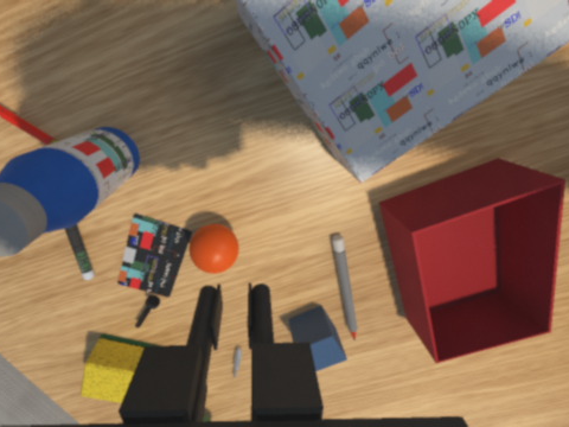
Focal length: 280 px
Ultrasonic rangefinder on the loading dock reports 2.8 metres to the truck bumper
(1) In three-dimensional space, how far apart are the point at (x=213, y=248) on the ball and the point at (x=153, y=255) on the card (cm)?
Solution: 8.1
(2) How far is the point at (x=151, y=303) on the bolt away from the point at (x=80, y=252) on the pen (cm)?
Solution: 8.2
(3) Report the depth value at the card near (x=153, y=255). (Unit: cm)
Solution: 25.3
